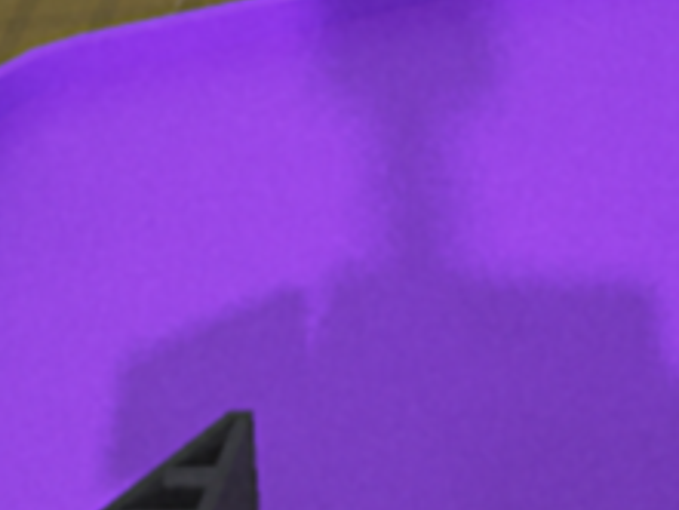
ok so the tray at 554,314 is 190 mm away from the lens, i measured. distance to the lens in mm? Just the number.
190
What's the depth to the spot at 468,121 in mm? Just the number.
226
